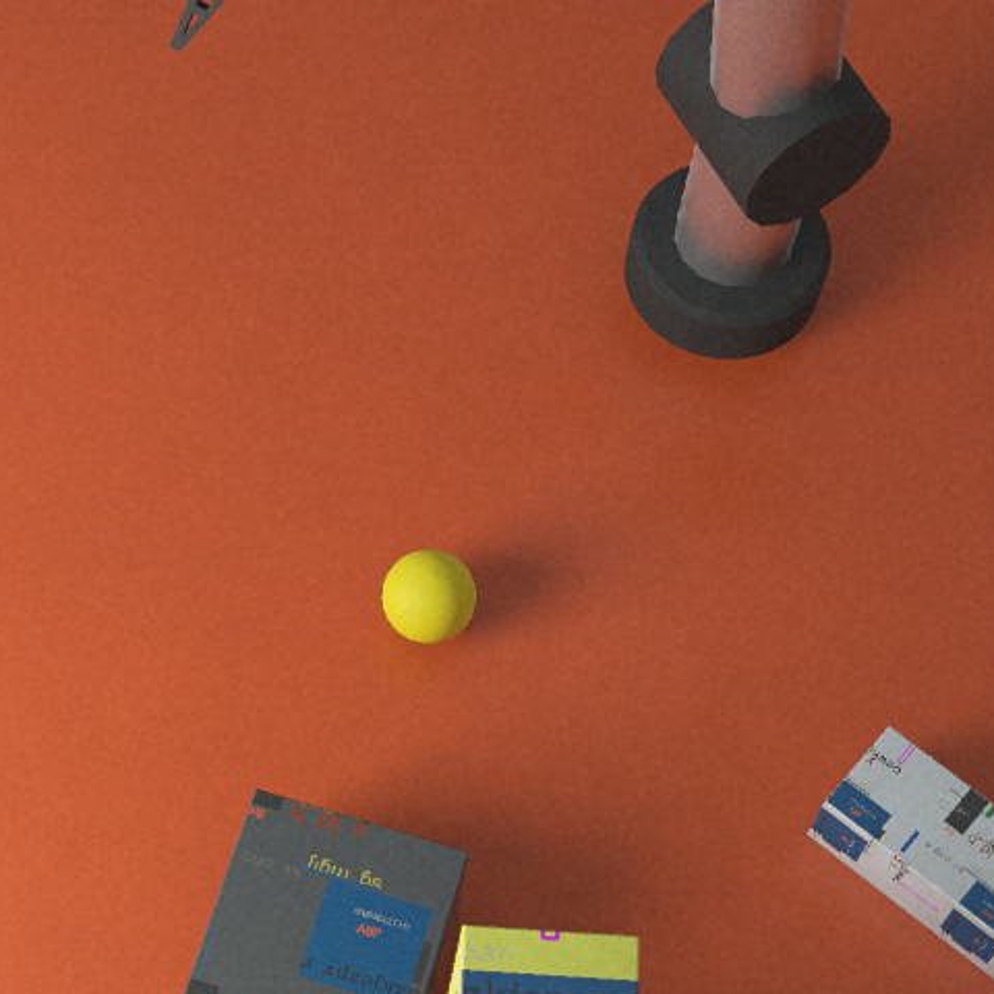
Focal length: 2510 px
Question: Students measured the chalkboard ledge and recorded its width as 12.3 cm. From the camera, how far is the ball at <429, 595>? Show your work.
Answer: Real span ≈ 3.8 cm
Edges: (384, 596), (475, 596)
Apparent span = 475 - 384 = 91 px
Distance = focal length · real span / apparent span = 2510 · 3.8 / 91 = 104.8 cm
